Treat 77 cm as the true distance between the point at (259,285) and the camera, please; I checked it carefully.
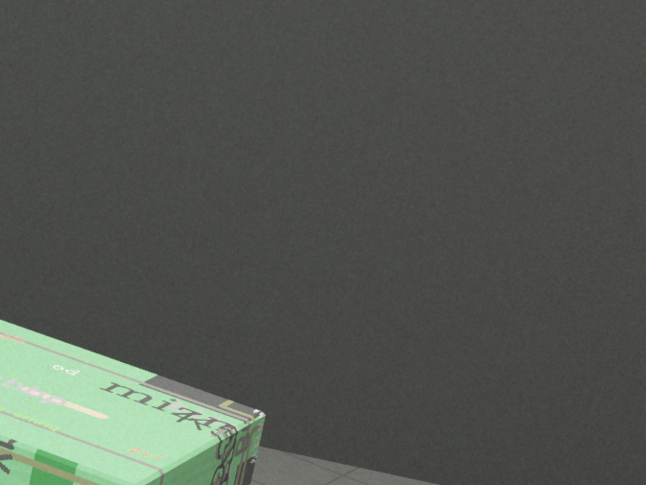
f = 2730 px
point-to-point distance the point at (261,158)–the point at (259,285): 4 cm
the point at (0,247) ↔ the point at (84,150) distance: 4 cm
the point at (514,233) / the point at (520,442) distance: 6 cm
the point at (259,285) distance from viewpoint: 77 cm
